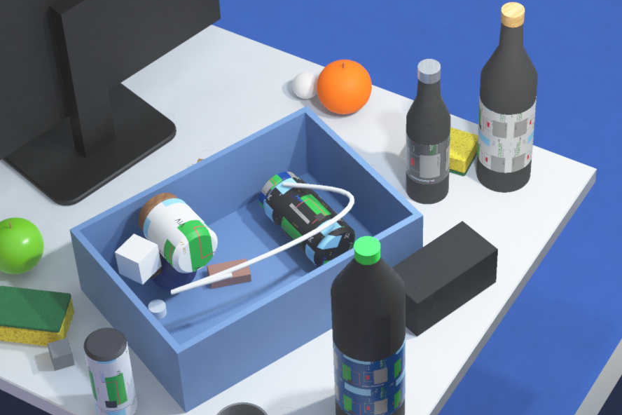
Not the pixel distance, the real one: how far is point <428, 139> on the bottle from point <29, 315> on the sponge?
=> Approximately 0.58 m
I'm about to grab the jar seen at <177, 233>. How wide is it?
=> Approximately 0.07 m
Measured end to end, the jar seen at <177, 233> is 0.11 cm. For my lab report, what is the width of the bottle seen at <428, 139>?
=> Approximately 0.06 m
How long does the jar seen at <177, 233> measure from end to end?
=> Roughly 0.11 m. The 0.11 cm figure must have the wrong number or unit.
